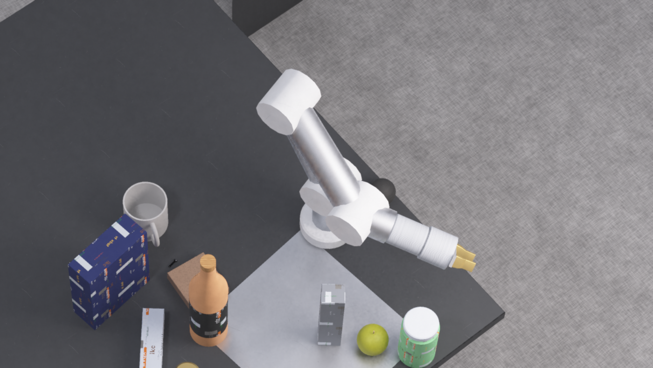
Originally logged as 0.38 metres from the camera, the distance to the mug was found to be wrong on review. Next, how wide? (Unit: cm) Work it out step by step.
Distance: about 473.7 cm
Edge pixels: (130, 187), (166, 228)
Size in pixels = sqrt((166 - 130)^2 + (228 - 187)^2) = 55 px
Focal length: about 2330 px
Actual size = distance * size in pixels / focal length = 473.7 * 55 / 2330 = 11.2 cm
